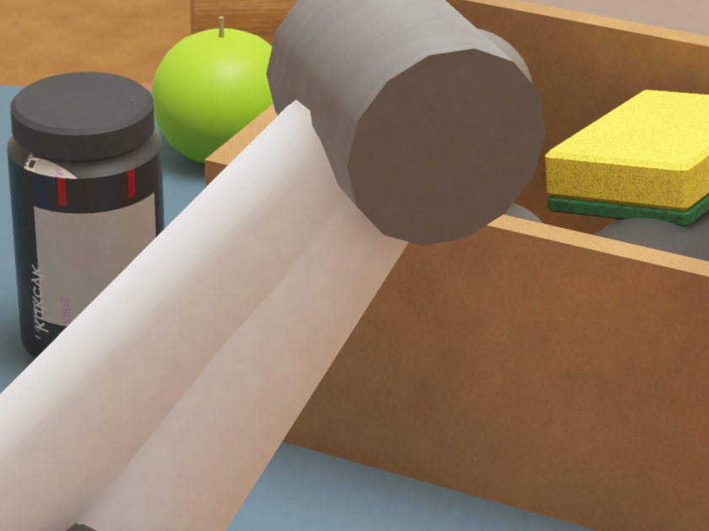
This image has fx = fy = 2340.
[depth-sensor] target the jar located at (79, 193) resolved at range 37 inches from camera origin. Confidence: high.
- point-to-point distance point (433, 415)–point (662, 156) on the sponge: 5.3 inches
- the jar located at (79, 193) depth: 37 inches
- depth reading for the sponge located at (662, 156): 35.7 inches
